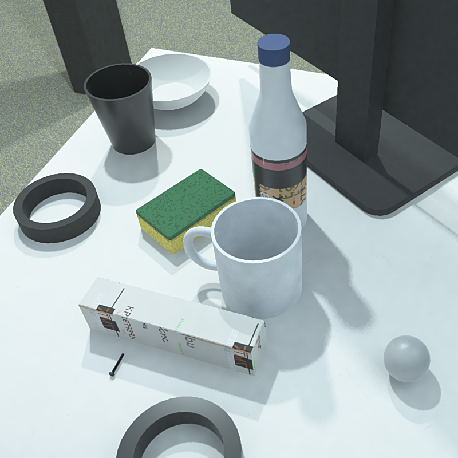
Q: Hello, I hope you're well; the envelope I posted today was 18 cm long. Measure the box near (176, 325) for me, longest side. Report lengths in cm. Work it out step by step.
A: Distance ≈ 57.0 cm
Edges: (83, 298), (264, 349)
Size in pixels = √((264 - 83)² + (349 - 298)²) = 188 px
Focal length ≈ 590 px
Physical size = distance × size in pixels / focal length = 57.0 × 188 / 590 = 18.2 cm
